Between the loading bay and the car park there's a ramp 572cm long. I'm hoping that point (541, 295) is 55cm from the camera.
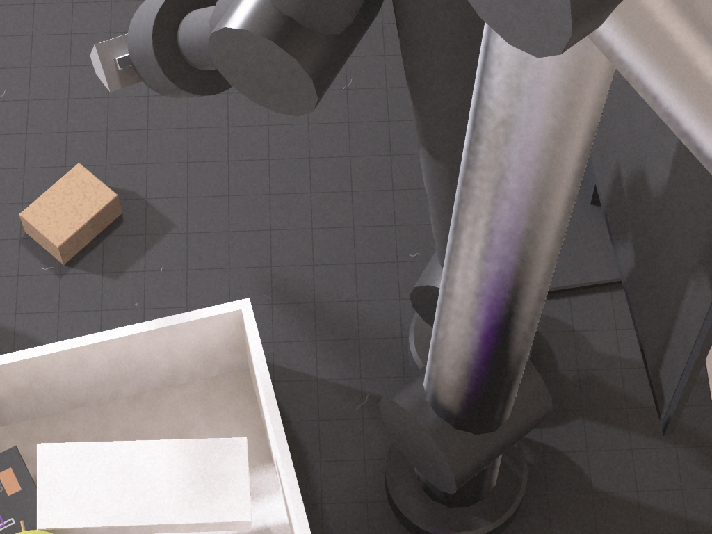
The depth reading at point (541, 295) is 108cm.
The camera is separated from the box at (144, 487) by 136cm.
